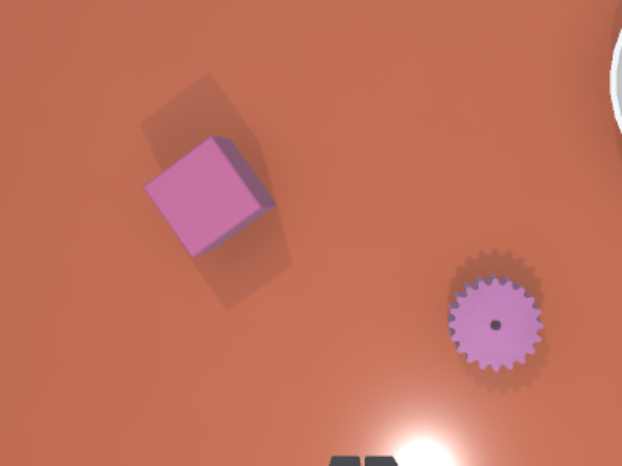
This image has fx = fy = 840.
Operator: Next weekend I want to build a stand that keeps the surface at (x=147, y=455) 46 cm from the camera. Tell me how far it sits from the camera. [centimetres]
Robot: 50 cm.
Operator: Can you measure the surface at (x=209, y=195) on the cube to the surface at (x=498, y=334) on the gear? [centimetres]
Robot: It's about 16.9 cm.
